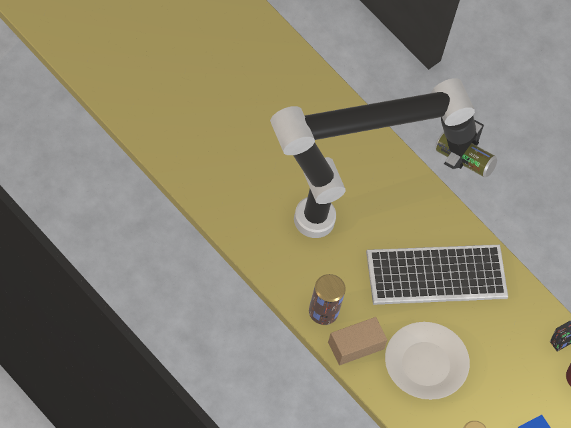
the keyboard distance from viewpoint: 5.51 metres.
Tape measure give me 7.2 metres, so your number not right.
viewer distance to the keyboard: 7.2 metres.
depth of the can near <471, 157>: 7.2 metres.
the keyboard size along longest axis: 0.39 metres.
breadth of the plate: 0.24 metres.
